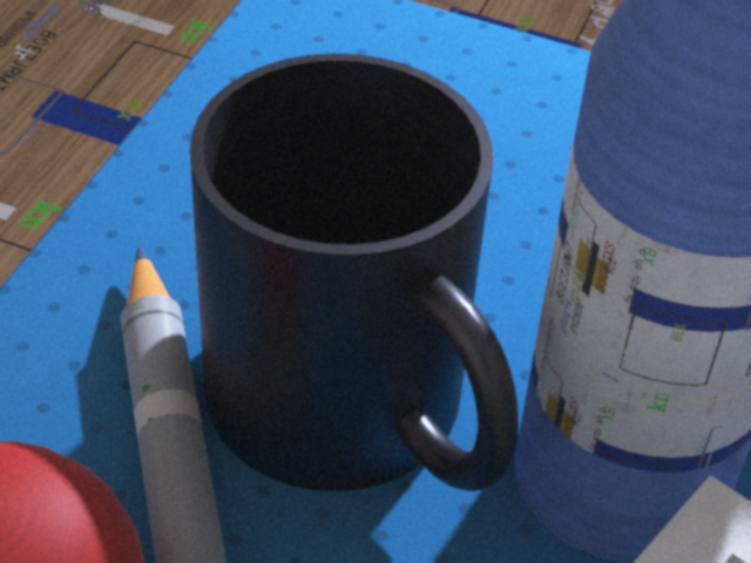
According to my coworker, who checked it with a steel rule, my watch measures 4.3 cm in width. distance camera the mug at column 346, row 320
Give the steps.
Real size ≈ 7.1 cm
Edges: (197, 284), (477, 267)
Apparent size = √((477 - 197)² + (284 - 267)²) = 281 px
Focal length ≈ 1480 px
Depth = focal length · real size / apparent size = 1480 · 7.1 / 281 = 37.4 cm
